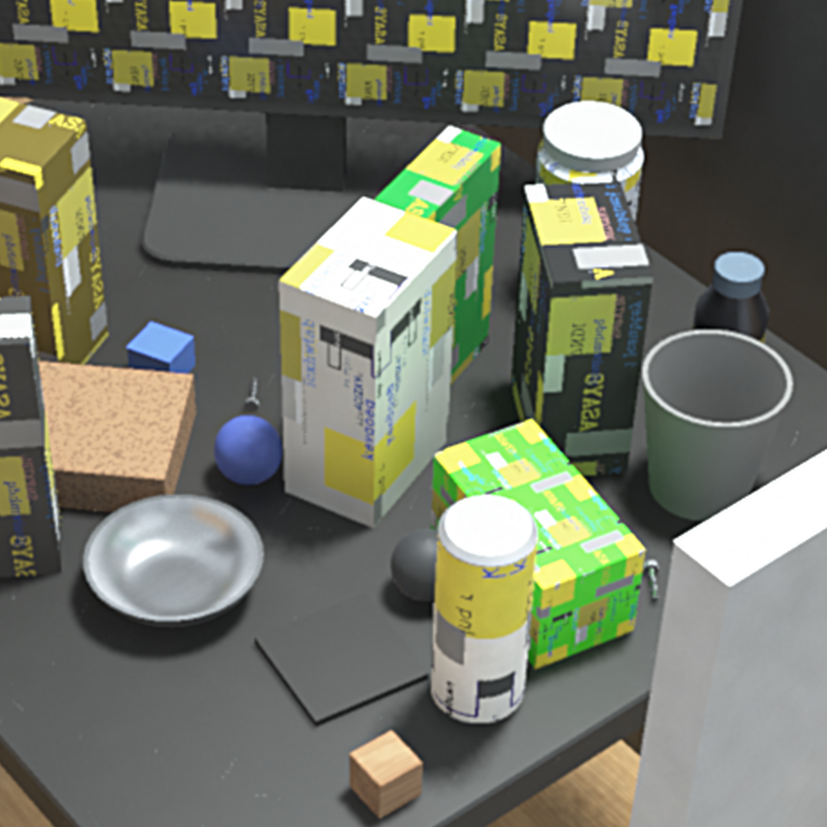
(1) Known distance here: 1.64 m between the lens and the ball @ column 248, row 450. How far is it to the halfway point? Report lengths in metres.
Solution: 0.82 m
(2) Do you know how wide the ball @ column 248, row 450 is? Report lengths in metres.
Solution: 0.05 m
